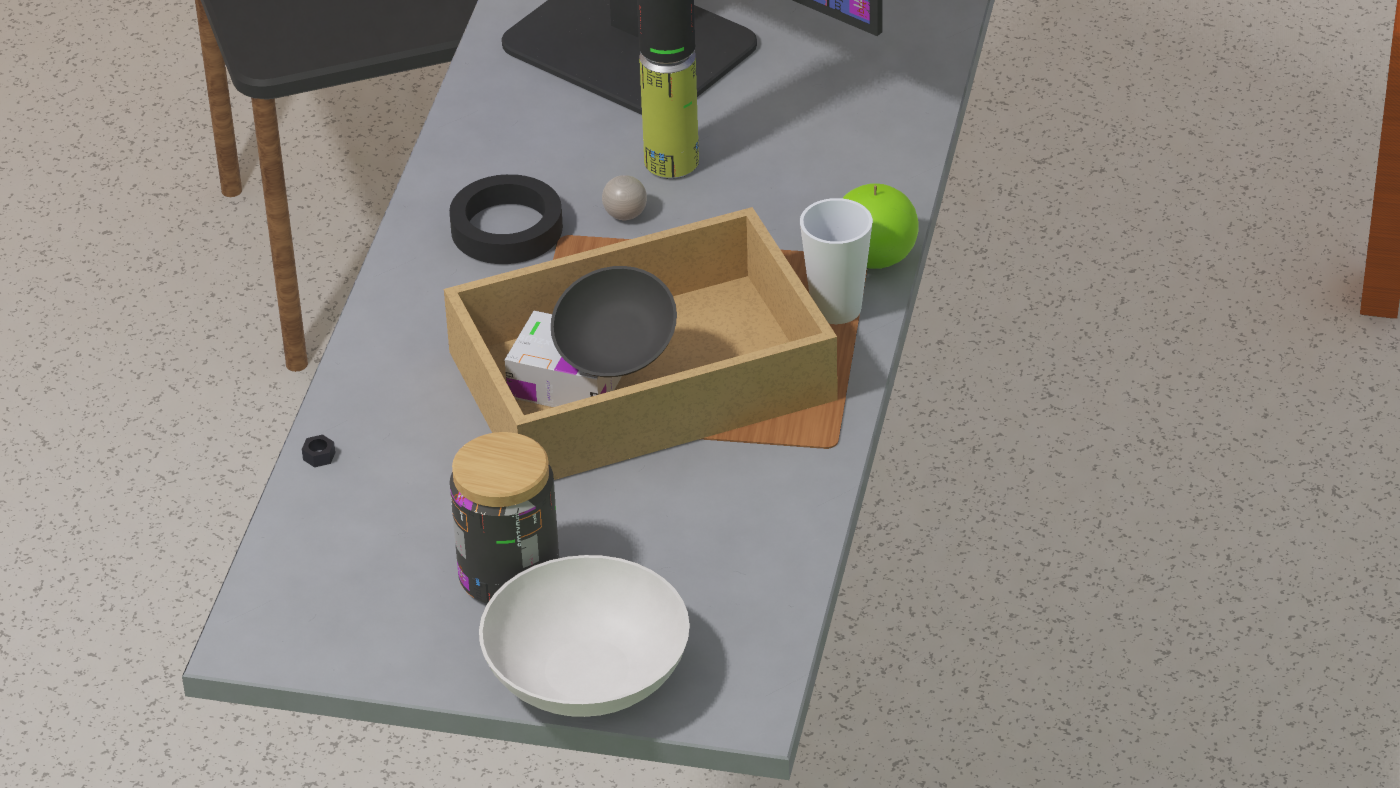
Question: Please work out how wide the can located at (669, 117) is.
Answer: 0.05 m

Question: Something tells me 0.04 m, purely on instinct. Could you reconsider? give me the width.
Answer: 0.05 m

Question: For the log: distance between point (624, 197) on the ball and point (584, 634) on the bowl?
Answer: 0.55 m

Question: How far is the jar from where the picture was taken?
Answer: 3.11 m

